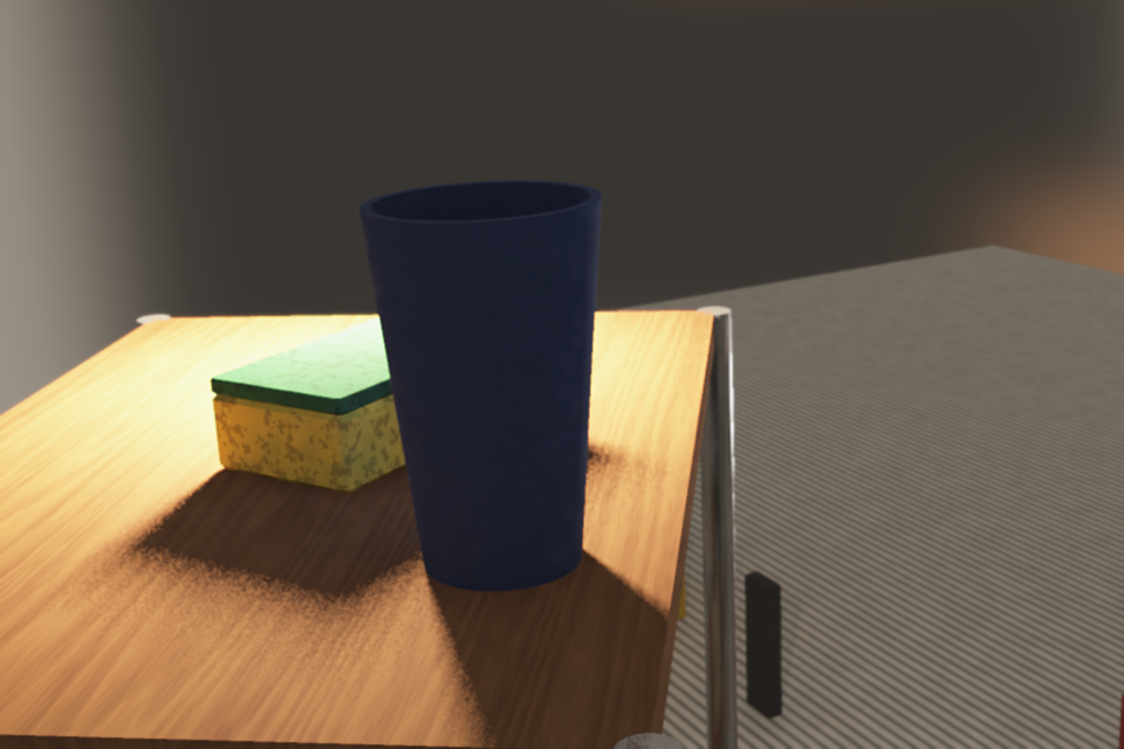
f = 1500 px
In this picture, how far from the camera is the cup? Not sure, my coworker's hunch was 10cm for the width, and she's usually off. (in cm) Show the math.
True span ≈ 5.5 cm
Edges: (391, 386), (590, 386)
Span in the image = 590 - 391 = 199 px
Distance from the camera = focal length * true span / span in the image = 1500 * 5.5 / 199 = 41.5 cm
